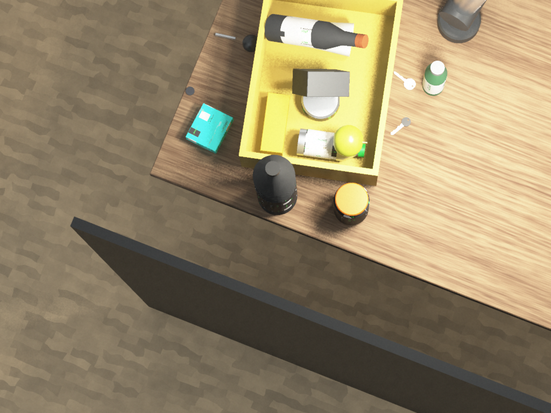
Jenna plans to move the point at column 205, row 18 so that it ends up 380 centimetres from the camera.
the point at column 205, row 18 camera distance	460 centimetres
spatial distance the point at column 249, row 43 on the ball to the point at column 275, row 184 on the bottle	43 centimetres
